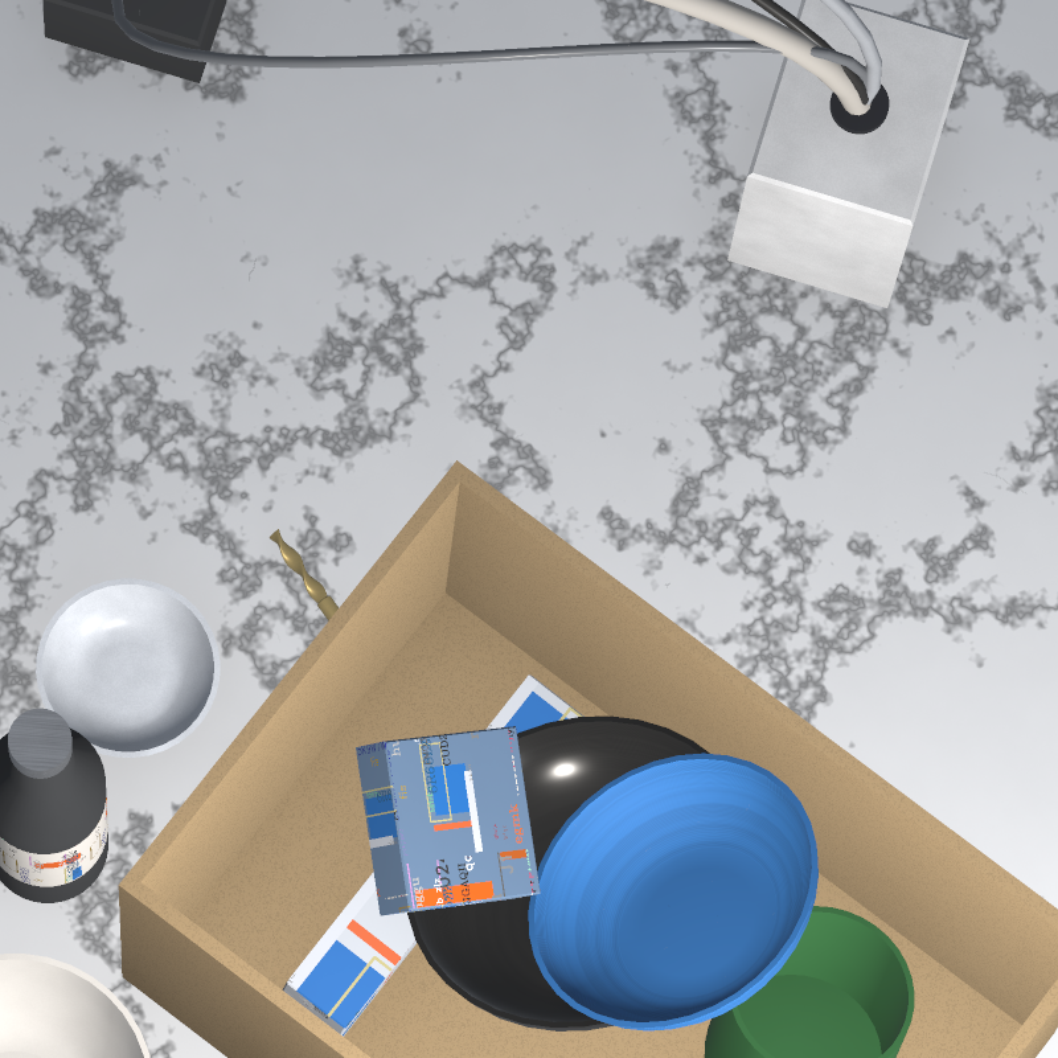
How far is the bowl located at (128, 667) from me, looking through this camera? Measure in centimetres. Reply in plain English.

Approximately 395 centimetres.

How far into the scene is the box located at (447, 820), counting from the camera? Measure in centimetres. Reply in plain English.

372 centimetres, roughly.

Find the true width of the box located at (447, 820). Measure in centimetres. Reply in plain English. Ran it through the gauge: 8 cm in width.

8 centimetres, as you mentioned.

